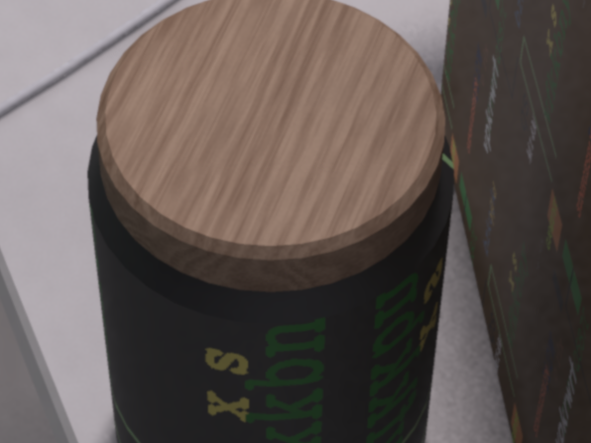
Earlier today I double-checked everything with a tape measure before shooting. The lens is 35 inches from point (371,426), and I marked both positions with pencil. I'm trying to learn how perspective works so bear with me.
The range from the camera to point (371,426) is 35 inches.
